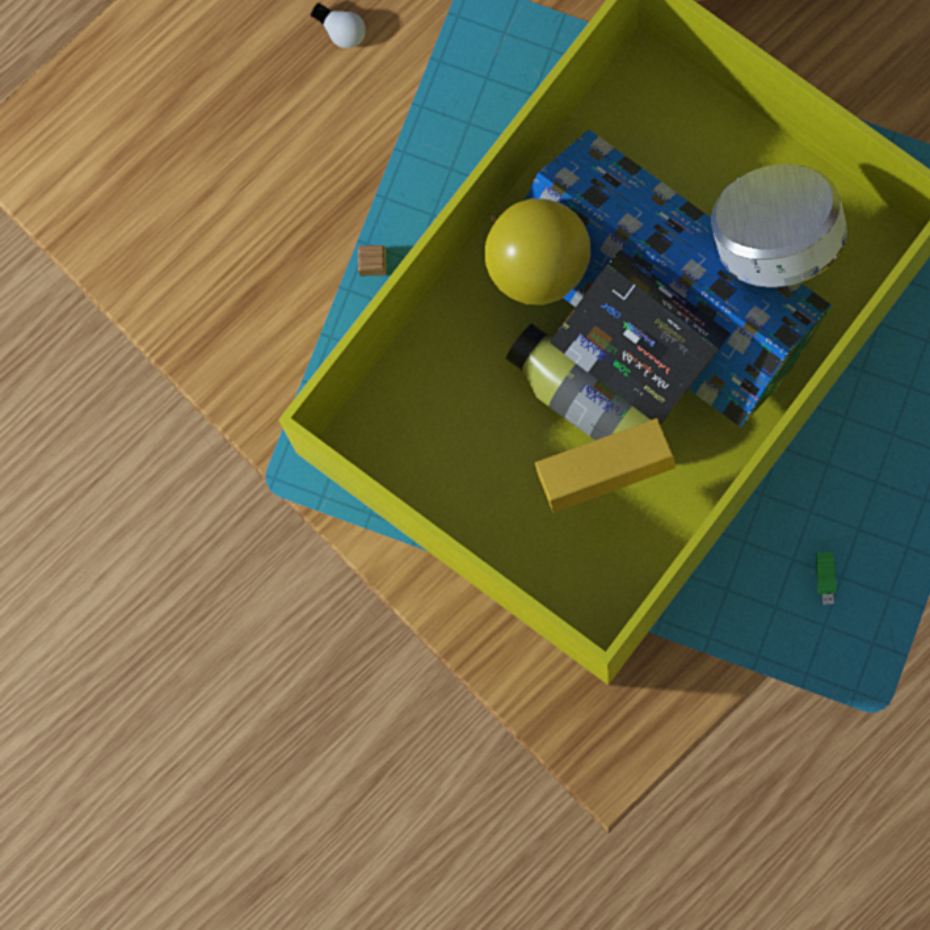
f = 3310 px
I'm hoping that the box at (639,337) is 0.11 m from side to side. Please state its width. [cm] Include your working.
Distance ~ 212.3 cm
Opposite edges: (584, 295), (694, 379)
Size in the image = sqrt((694 - 584)**2 + (379 - 295)**2) = 138 px
True size = distance * size in the image / focal length = 212.3 * 138 / 3310 = 8.9 cm
